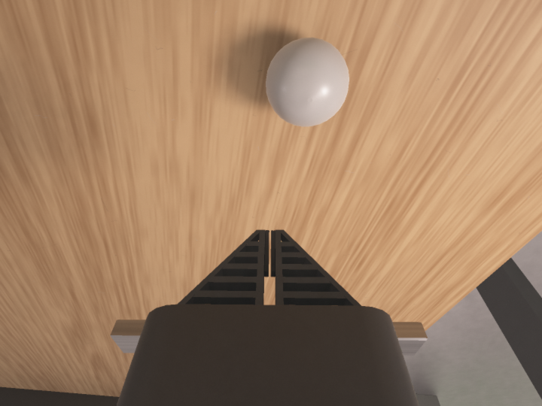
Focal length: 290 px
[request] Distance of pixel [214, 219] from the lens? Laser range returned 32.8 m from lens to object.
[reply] Roughly 32.8 cm. The 32.8 m figure must have the wrong number or unit.
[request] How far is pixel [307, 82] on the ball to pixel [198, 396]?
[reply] around 16.5 cm
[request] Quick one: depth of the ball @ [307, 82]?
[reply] around 17.5 cm
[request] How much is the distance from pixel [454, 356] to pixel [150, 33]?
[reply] around 255.8 cm
